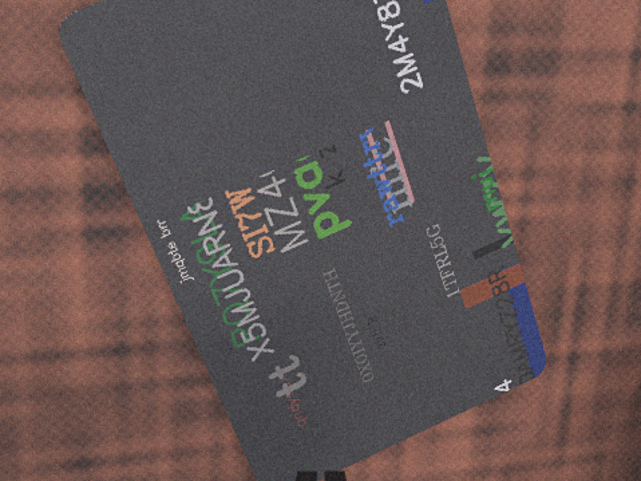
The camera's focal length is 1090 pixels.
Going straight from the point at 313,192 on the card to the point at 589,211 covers 4.9 cm.
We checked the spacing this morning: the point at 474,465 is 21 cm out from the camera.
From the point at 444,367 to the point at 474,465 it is 2.4 cm.
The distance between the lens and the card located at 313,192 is 18.1 cm.
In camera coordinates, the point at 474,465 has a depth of 21 cm.
